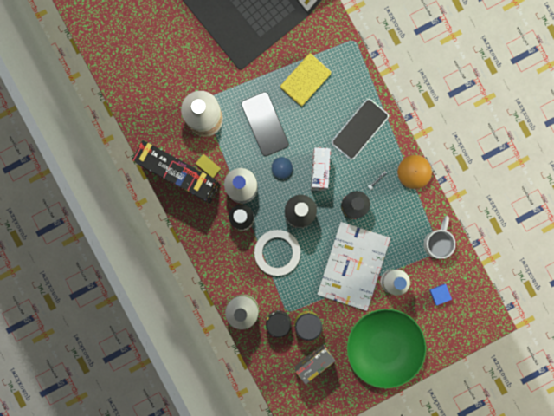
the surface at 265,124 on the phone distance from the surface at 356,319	0.53 m
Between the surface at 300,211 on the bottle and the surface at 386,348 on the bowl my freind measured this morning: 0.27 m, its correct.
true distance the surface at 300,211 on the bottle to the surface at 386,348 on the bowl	0.27 m
